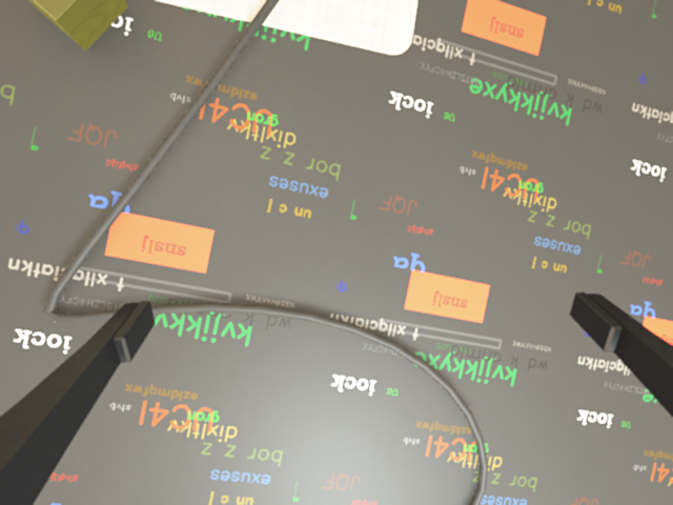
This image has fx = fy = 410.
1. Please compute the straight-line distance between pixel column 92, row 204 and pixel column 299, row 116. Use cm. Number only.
11.5
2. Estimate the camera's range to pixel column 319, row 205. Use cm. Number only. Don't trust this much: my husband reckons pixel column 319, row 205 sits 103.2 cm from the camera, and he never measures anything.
22.8
